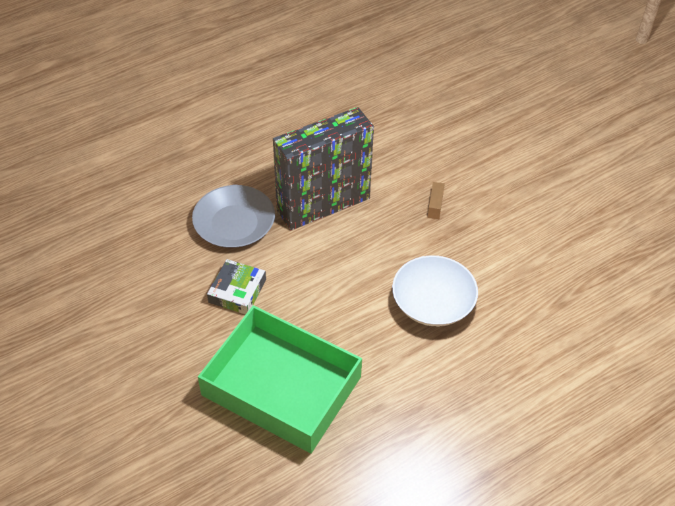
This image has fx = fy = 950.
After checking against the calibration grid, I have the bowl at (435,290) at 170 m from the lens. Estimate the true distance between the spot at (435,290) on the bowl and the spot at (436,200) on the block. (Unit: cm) 20 centimeters.
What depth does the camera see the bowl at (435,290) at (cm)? It looks closer to 173 centimeters, so I'd double-check that 170 m.
